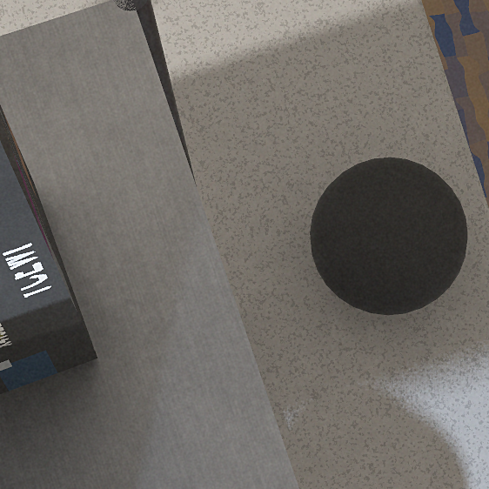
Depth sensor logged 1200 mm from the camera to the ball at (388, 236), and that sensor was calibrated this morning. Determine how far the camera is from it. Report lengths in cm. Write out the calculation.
Depth = 120.0 cm, as given
No estimate is needed, so the answer is 120.0 cm.
